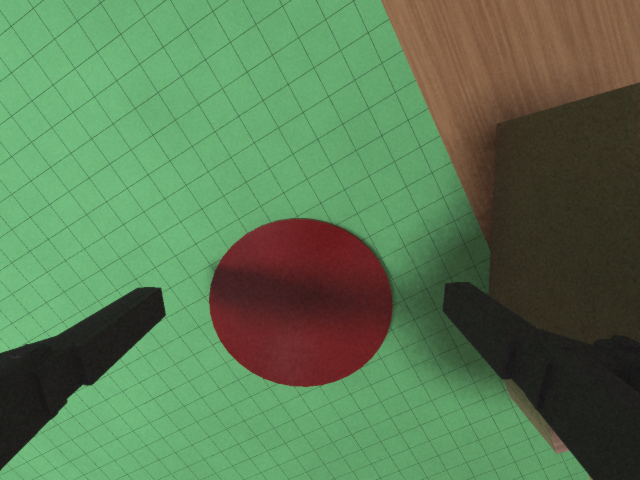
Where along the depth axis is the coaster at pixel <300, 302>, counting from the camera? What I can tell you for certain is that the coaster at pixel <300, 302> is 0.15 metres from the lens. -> 0.15 metres
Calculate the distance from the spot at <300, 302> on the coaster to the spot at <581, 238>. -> 0.12 metres
